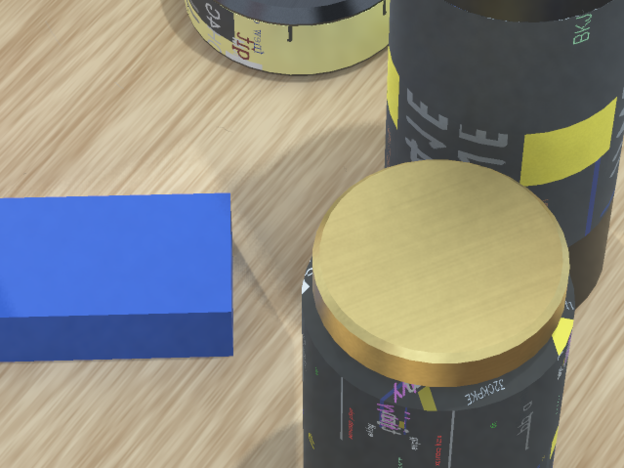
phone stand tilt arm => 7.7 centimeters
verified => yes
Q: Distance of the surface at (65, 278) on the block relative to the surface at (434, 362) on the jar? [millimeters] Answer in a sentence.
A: I get 180mm.
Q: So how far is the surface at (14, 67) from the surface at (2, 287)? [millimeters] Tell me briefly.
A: Straight line: 121mm.
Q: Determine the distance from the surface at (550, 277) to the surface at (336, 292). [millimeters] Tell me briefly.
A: roughly 58mm
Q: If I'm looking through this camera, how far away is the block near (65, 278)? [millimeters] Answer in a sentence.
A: I'd estimate 767mm.
